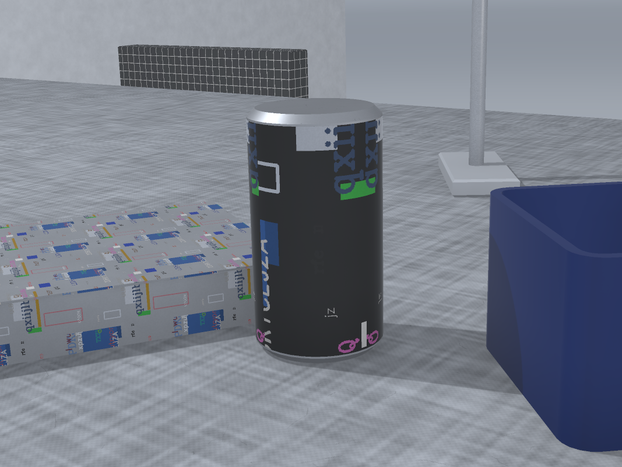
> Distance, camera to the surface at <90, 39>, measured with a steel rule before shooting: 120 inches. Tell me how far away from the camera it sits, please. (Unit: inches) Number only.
120
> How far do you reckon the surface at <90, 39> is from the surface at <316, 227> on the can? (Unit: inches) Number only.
114.1
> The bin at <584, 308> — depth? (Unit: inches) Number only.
10.1
